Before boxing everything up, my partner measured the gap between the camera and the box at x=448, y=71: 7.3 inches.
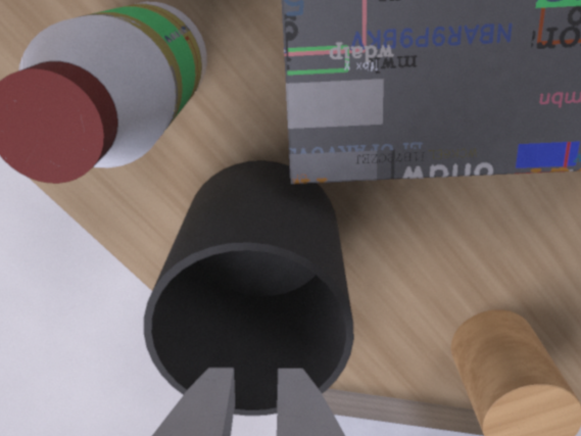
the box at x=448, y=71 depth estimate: 7.3 inches
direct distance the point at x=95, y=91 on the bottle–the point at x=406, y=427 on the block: 9.5 inches
